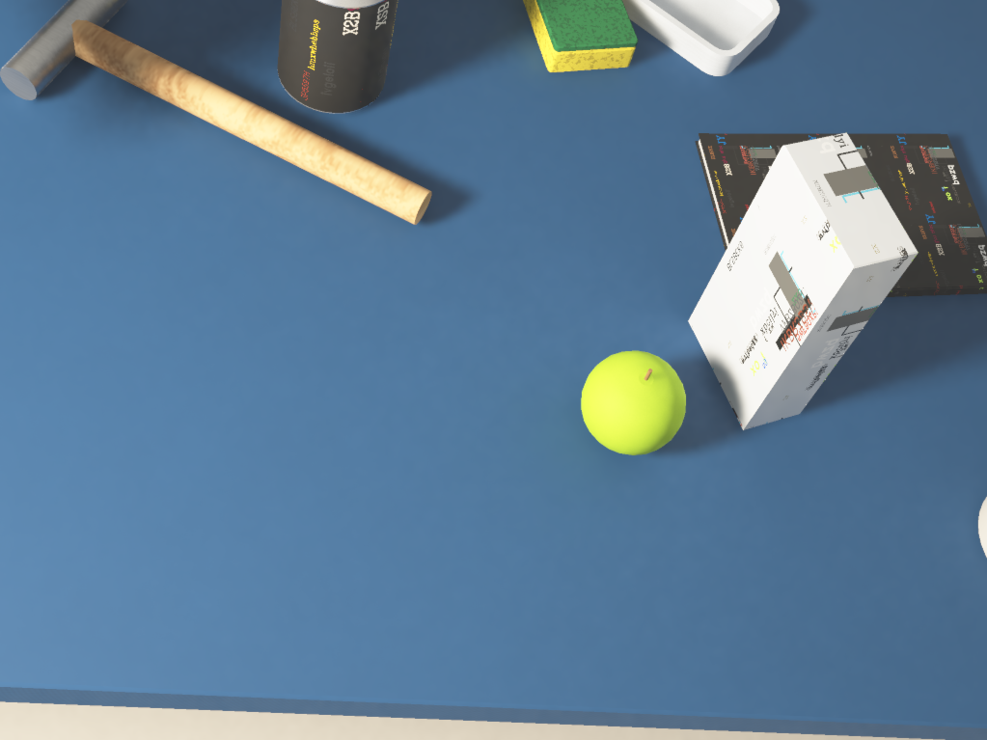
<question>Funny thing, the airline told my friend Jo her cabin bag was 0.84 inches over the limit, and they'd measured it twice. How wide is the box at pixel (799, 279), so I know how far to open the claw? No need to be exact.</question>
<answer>roughly 4 inches</answer>
